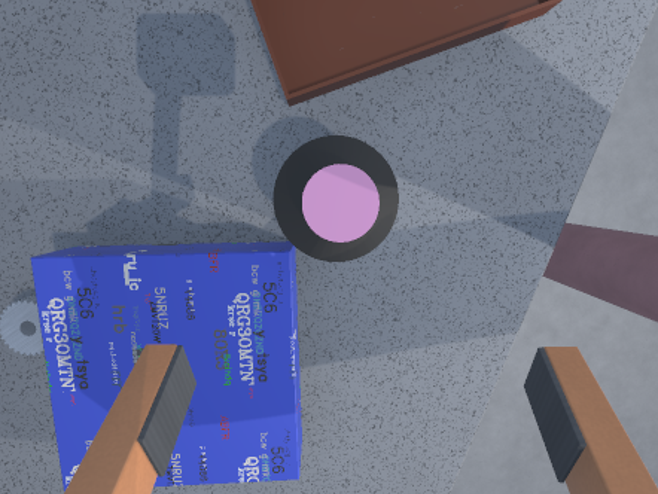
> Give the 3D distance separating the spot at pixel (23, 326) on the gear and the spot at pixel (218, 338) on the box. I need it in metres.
0.142 m.
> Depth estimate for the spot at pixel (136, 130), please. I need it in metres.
0.303 m.
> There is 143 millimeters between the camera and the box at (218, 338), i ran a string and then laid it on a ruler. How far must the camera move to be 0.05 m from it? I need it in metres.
0.093 m.
